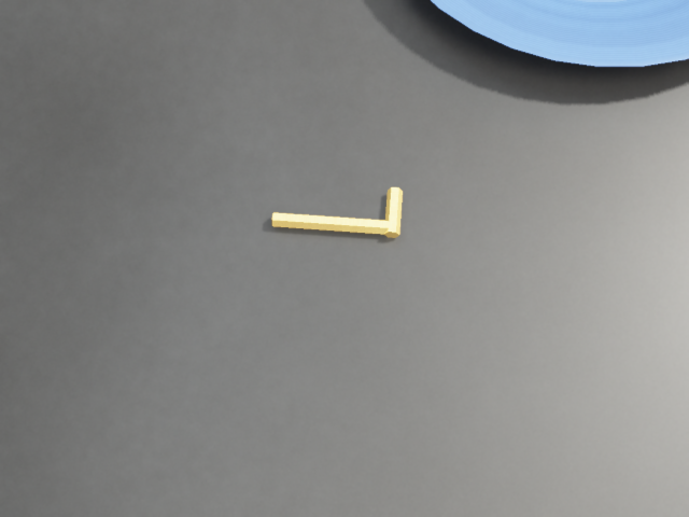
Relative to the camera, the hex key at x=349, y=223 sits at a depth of 17.2 inches.
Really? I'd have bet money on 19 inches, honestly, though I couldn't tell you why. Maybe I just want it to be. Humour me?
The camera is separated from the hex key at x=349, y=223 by 17.2 inches.
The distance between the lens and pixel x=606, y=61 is 17.8 inches.
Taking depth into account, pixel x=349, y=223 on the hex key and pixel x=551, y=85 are 4.4 inches apart.
